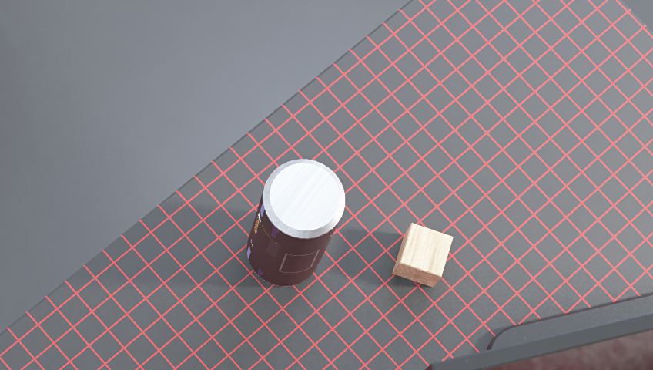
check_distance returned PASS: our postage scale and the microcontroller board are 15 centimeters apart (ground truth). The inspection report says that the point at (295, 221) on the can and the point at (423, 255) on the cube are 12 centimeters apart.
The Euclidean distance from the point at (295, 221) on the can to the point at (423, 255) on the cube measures 12 centimeters.
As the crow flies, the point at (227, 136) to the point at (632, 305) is 68 centimeters.
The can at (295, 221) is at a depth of 89 centimeters.
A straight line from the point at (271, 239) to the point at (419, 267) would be 11 centimeters long.
